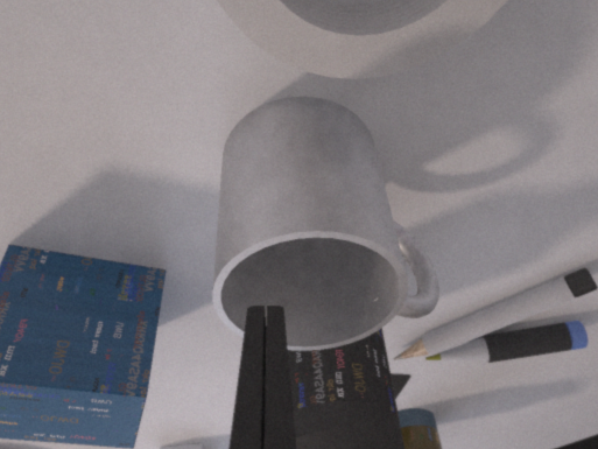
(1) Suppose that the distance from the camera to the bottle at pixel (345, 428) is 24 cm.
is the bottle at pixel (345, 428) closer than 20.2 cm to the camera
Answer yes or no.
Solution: no
